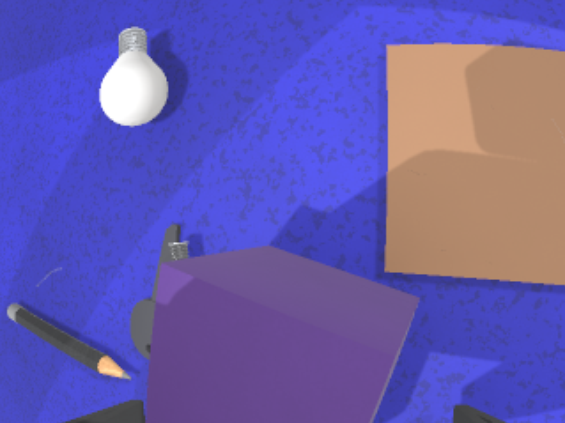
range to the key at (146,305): 14.8 cm
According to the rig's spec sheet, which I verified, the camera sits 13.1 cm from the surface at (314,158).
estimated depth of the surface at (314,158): 13.1 cm
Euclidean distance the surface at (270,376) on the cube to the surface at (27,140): 23.6 cm
